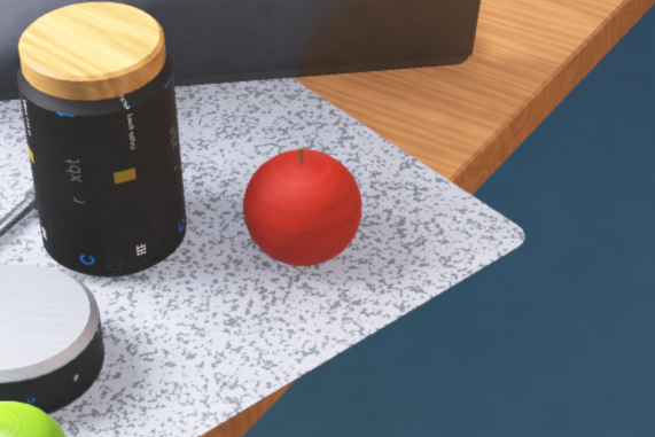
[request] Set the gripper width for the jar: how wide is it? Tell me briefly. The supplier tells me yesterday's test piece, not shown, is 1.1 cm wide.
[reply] The jar: about 7.6 cm.
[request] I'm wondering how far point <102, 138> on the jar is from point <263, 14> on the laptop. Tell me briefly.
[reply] roughly 18.8 cm
